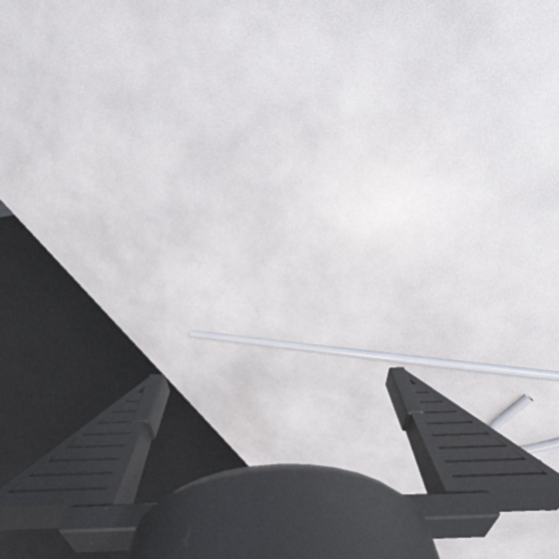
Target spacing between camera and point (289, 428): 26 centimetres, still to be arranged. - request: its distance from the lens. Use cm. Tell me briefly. About 28.3 centimetres.
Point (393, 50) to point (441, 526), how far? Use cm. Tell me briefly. Straight line: 20.5 centimetres.
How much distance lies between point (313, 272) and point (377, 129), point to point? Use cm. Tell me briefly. The distance is about 9.5 centimetres.
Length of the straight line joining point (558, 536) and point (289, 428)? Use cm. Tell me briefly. The distance is about 21.5 centimetres.
